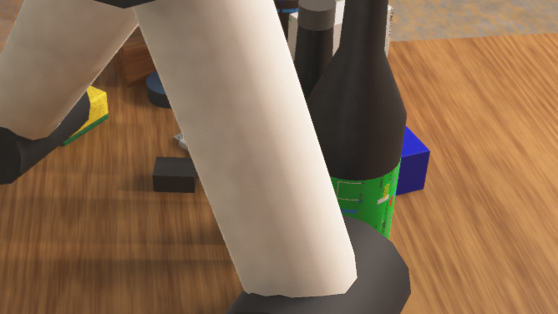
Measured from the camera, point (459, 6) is 111.1 inches away.
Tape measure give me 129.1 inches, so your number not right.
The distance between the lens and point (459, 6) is 129.1 inches.
